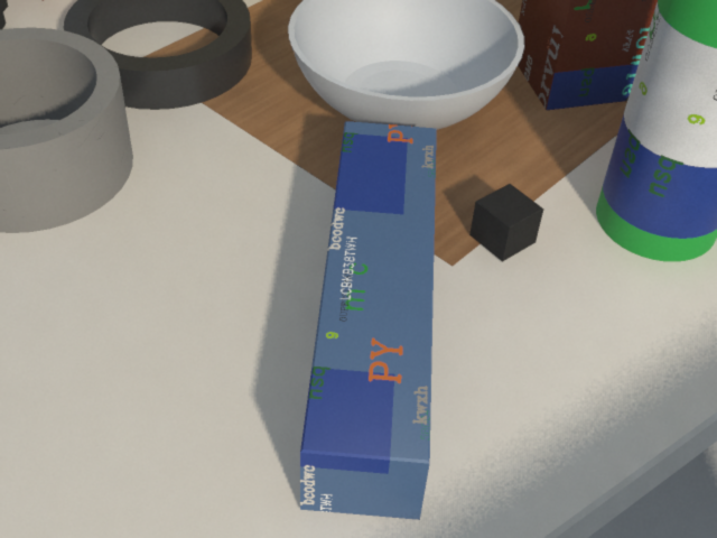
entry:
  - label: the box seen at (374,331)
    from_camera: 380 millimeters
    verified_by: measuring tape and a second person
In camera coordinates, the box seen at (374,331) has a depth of 380 millimeters.
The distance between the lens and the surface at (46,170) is 450 millimeters.
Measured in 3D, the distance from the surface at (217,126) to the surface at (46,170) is 119 millimeters.
